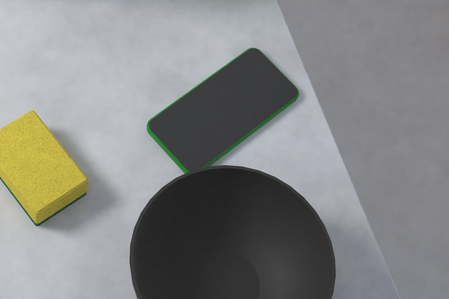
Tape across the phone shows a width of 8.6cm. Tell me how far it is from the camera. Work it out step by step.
Physical size ≈ 8.6 cm (from the question)
Opposite edges: (201, 82), (244, 139)
Size in the image = sqrt((244 - 201)^2 + (139 - 82)^2) = 71 px
Focal length ≈ 1080 px
Depth = focal length * physical size / size in the image = 1080 * 8.6 / 71 = 130.8 cm
